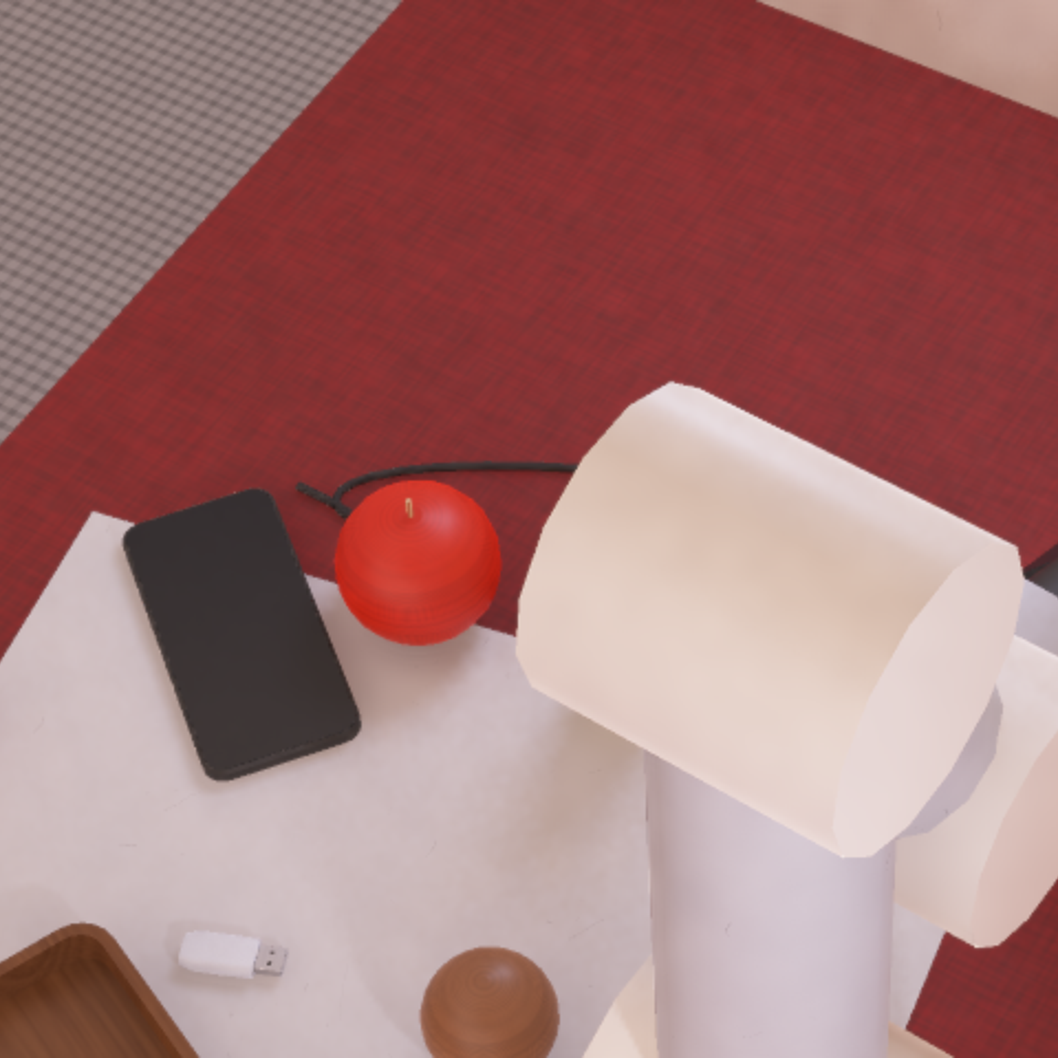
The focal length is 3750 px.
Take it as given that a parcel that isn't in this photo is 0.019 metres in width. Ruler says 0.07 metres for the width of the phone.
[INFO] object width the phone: 0.07 metres
